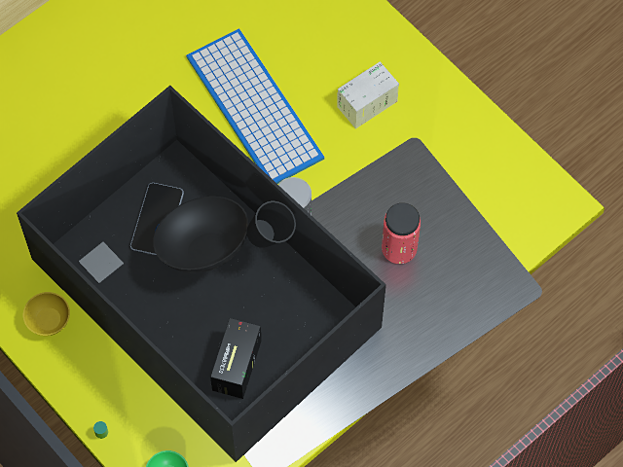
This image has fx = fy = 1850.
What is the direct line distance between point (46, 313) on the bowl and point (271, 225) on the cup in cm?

Around 49 cm

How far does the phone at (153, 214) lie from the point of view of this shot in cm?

Around 377 cm

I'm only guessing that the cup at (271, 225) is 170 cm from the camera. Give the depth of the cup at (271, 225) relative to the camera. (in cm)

Around 362 cm

